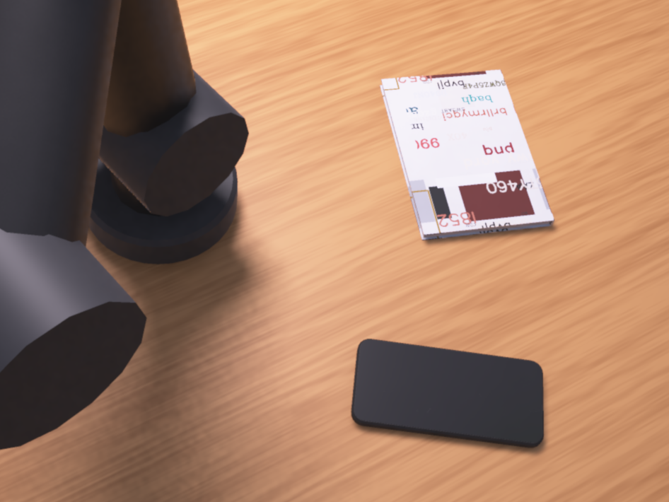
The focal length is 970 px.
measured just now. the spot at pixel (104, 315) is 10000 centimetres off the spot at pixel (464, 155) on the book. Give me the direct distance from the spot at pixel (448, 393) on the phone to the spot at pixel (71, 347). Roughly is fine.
38 centimetres
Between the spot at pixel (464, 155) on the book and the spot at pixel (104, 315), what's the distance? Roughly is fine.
It looks closer to 50 centimetres, so I'd double-check that 10000 centimetres.
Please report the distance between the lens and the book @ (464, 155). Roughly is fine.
88 centimetres
